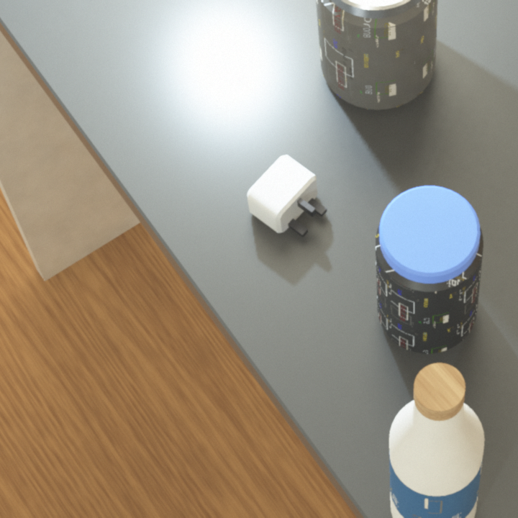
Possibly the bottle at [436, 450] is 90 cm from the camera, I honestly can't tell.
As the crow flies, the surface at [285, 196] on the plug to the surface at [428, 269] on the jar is 18 cm.
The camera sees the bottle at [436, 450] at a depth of 109.4 cm.
